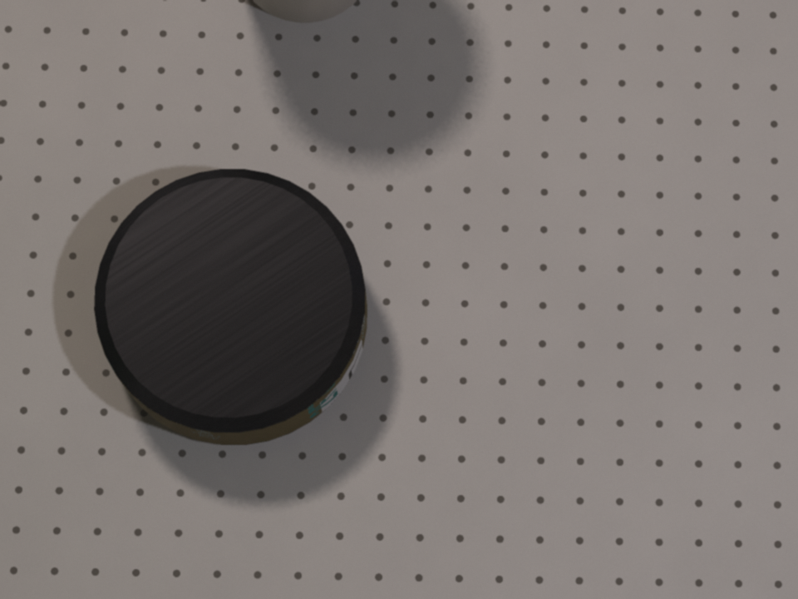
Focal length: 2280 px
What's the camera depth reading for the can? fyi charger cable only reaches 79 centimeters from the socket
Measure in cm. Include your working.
Physical size: about 8.5 cm
Edge pixels: (94, 306), (366, 306)
Size in pixels = 366 - 94 = 272 px
Distance from the camera = focal length * physical size / size in pixels = 2280 * 8.5 / 272 = 71.2 cm
